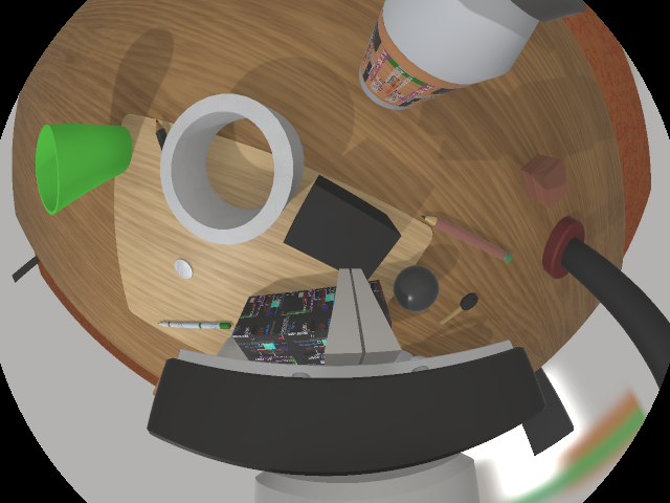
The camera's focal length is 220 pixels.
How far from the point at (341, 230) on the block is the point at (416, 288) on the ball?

3.2 inches

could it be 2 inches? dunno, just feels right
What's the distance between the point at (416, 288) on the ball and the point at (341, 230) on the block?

3.2 inches

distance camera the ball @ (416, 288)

6.6 inches

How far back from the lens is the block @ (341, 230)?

5.4 inches

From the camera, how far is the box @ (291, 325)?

6.8 inches

